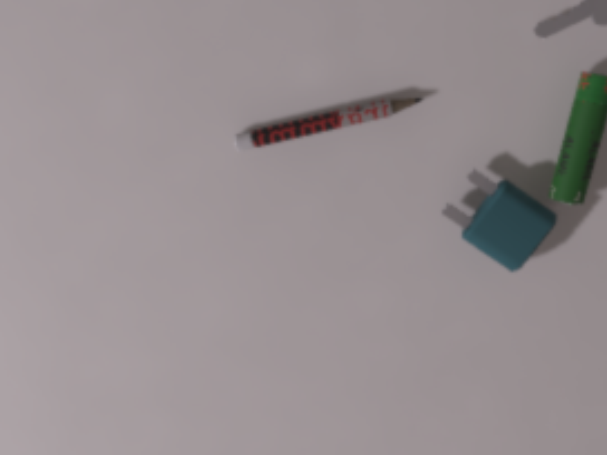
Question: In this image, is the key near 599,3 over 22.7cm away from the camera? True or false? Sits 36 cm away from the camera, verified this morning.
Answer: true

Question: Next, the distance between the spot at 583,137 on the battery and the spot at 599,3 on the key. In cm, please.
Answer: The Euclidean distance from the spot at 583,137 on the battery to the spot at 599,3 on the key measures 5.5cm.

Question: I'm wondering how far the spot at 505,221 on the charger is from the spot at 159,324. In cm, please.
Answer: Taking depth into account, the spot at 505,221 on the charger and the spot at 159,324 are 17.1cm apart.

